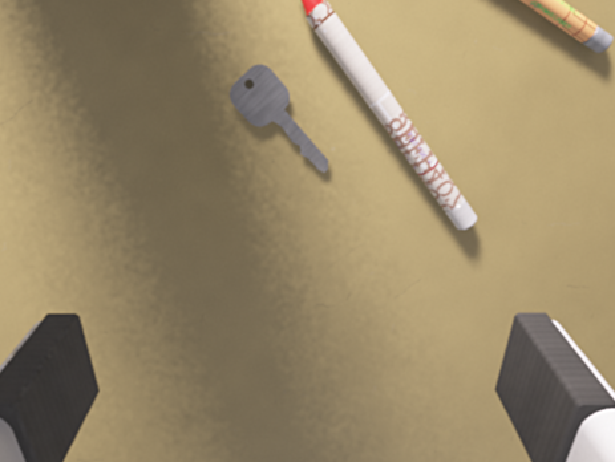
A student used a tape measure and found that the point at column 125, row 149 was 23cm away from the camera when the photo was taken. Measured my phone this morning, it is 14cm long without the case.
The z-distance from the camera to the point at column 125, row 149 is 23cm.
